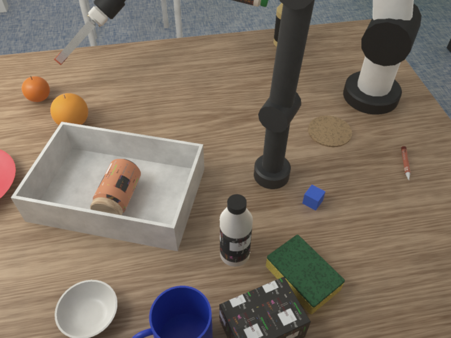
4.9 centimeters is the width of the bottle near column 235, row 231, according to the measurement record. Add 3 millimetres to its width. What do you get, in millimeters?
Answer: 52 millimetres
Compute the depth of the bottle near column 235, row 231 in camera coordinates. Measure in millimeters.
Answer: 672 millimetres
